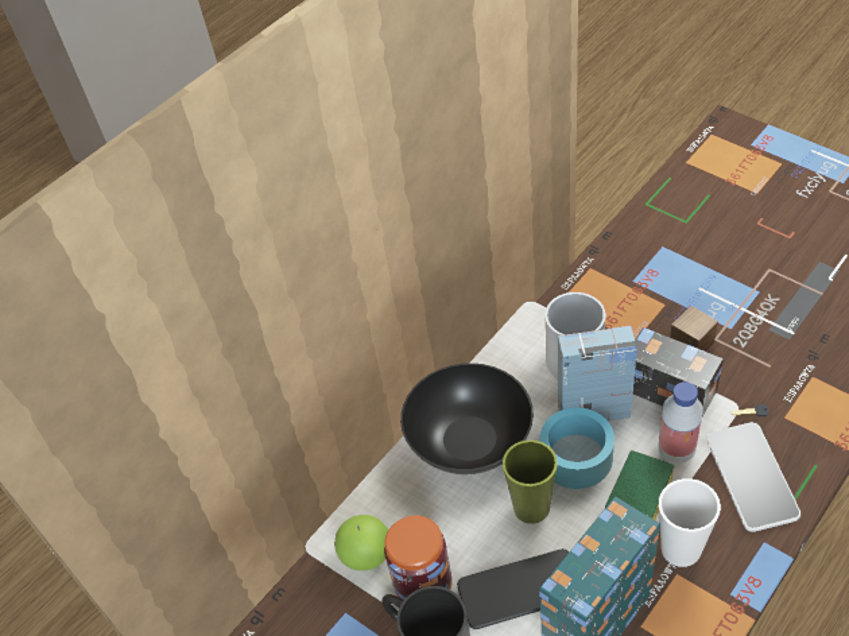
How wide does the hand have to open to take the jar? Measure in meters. Approx. 0.07 m.
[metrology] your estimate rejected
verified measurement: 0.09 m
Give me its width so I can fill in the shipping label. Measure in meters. 0.09 m.
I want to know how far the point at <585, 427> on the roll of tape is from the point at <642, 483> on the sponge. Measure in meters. Approx. 0.16 m.
